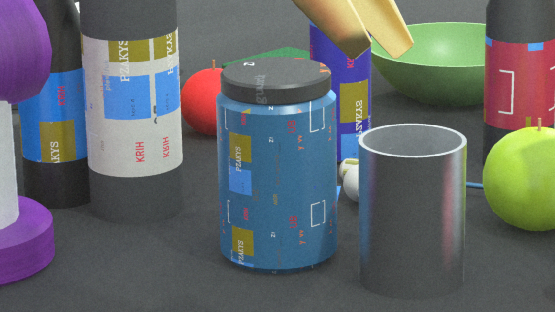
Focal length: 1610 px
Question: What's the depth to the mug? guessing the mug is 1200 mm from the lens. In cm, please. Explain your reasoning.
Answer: Actual size ≈ 7.4 cm
Opposite edges: (358, 211), (465, 211)
Size in the image = 465 − 358 = 107 px
Depth = focal length × actual size / size in the image = 1610 × 7.4 / 107 = 111.3 cm
